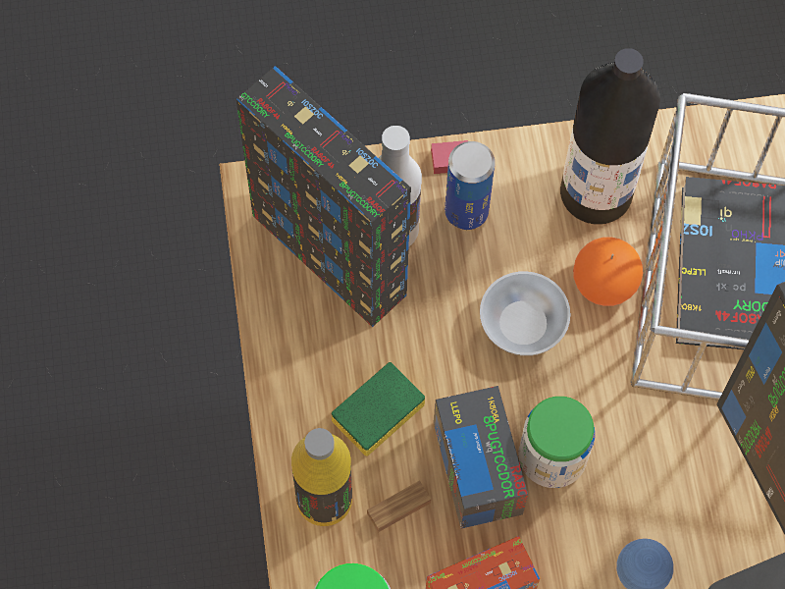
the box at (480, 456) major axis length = 0.14 m
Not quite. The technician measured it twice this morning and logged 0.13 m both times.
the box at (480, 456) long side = 0.13 m
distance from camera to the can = 1.9 m
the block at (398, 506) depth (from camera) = 1.86 m
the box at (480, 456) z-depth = 1.82 m
